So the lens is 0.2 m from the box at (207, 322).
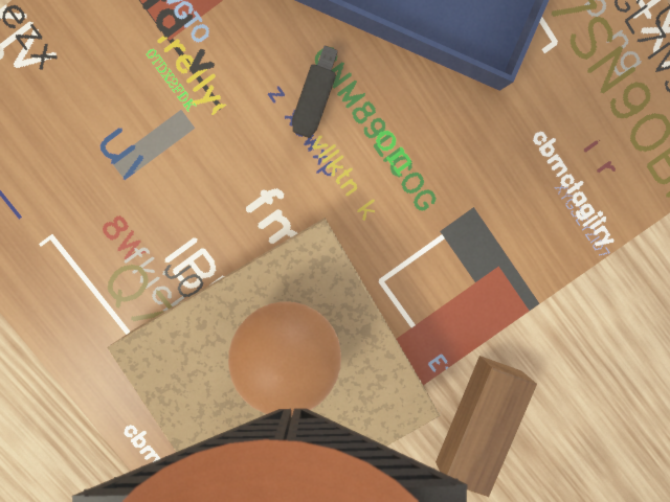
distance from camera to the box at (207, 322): 0.2 m
